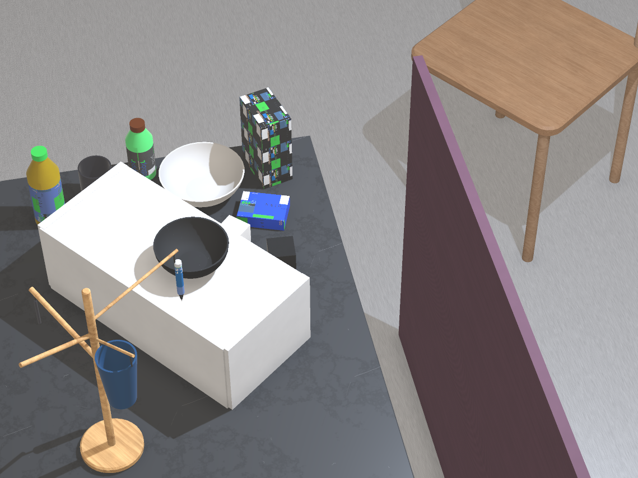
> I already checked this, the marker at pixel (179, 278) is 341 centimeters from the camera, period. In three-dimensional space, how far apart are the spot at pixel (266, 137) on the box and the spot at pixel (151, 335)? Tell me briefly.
65 centimeters
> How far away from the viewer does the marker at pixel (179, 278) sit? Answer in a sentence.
I'll go with the given 341 centimeters.
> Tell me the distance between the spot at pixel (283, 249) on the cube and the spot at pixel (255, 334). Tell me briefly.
Straight line: 40 centimeters.
